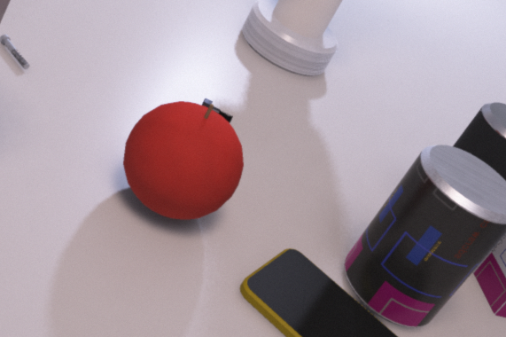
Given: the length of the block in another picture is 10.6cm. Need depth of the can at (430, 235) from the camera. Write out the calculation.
True size ~ 12.6 cm
Edges: (366, 307), (487, 164)
Size in pixels = sqrt((487 - 366)**2 + (307 - 164)**2) = 187 px
Focal length ~ 760 px
Depth = focal length * true size / size in pixels = 760 * 12.6 / 187 = 51.2 cm
